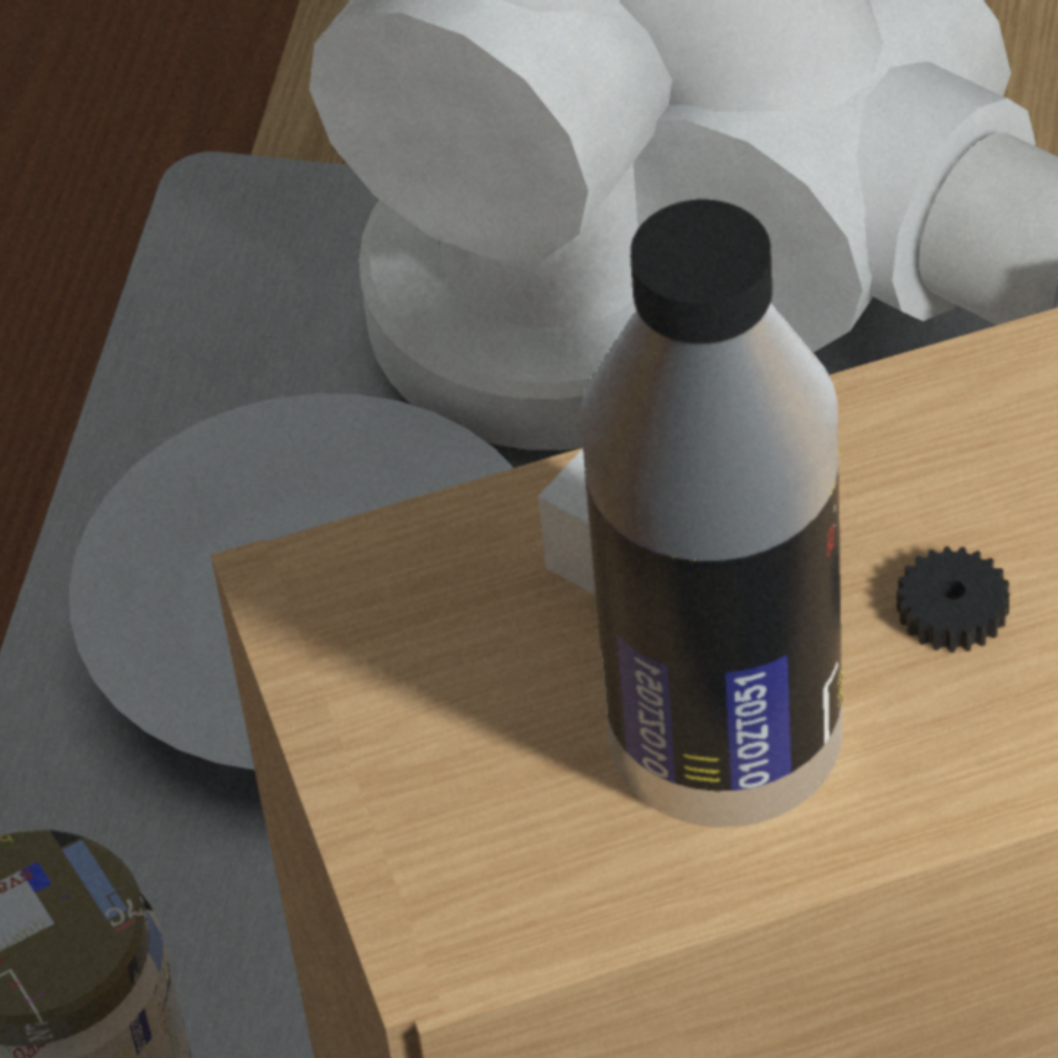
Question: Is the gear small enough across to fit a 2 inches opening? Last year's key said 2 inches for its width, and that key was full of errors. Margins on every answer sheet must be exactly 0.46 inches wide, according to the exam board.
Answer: Yes.

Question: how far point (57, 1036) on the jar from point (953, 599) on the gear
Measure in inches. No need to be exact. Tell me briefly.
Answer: 12 inches or so.

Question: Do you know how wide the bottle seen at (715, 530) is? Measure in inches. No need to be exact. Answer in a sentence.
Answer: That'd be about 2 inches.

